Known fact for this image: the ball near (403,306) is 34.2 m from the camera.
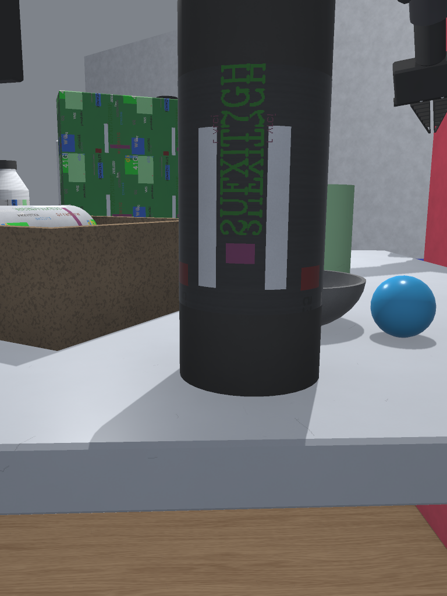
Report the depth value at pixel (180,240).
I'd estimate 26.5 cm.
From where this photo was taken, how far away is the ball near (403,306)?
It looks closer to 34.2 cm, so I'd double-check that 34.2 m.
